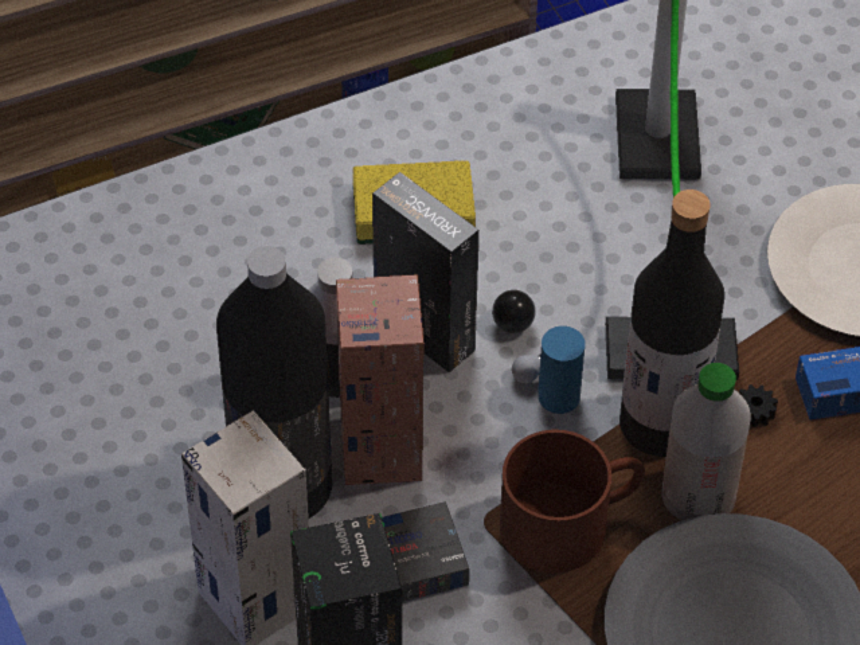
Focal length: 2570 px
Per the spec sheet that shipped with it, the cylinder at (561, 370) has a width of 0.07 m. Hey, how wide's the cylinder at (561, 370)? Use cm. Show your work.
Real size: about 7.0 cm (given)
So the width is 7.0 cm.
